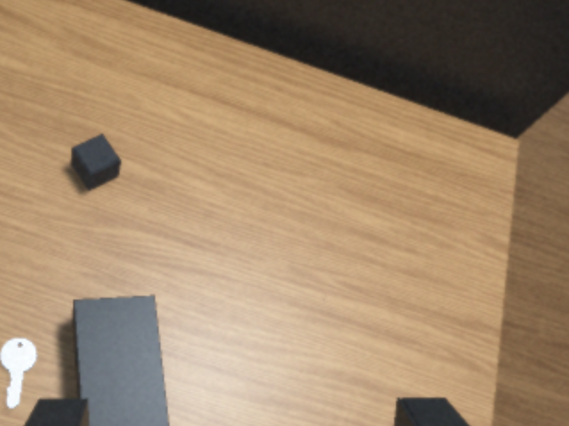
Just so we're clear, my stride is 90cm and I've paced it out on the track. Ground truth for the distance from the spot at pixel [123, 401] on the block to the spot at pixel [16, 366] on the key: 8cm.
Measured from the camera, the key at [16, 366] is 42cm away.
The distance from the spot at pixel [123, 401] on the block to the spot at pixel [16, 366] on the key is 8cm.
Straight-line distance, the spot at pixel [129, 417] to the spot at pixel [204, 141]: 23cm.
